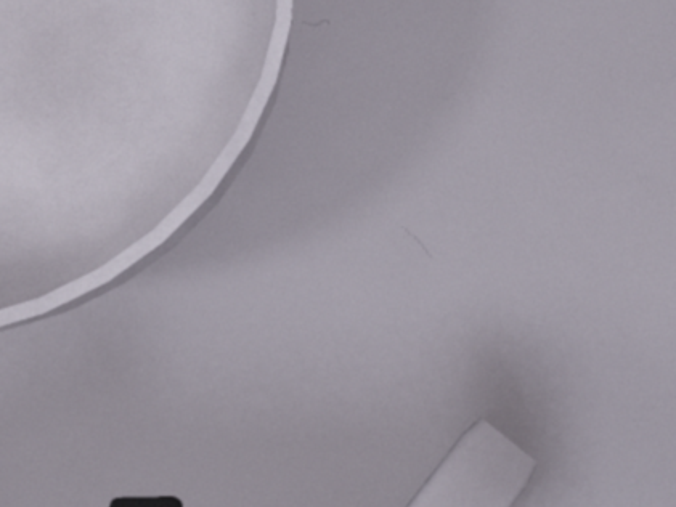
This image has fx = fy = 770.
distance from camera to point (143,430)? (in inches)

That's 7.9 in.

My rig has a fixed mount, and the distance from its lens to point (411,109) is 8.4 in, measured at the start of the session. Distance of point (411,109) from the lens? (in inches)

The depth is 8.4 in.

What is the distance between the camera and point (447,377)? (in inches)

The depth is 7.8 in.

